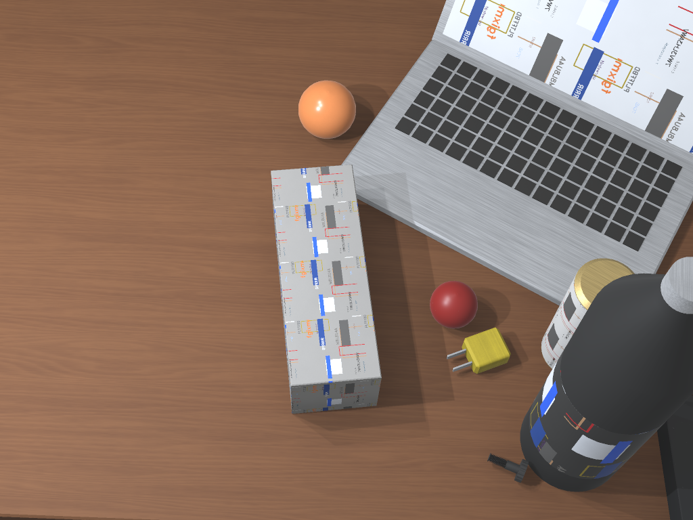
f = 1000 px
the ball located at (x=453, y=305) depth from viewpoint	874 mm
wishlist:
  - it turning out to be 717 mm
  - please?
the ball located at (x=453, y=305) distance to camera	874 mm
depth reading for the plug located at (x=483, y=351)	877 mm
